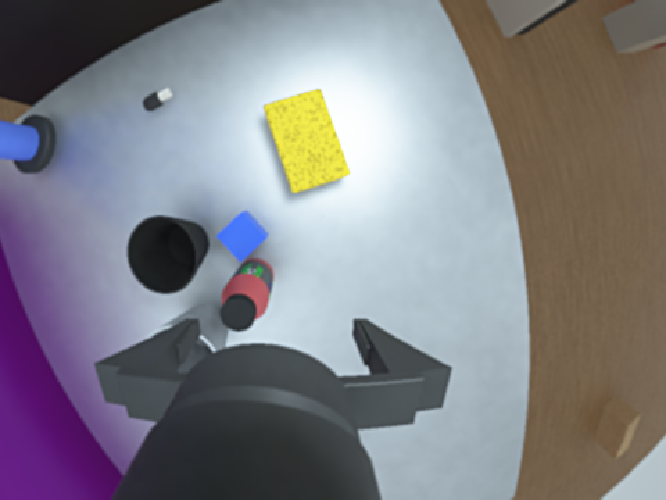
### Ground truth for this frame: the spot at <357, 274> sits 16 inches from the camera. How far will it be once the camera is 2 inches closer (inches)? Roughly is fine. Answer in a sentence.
It works out to 14 inches.

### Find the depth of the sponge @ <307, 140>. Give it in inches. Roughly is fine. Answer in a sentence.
That's 13 inches.

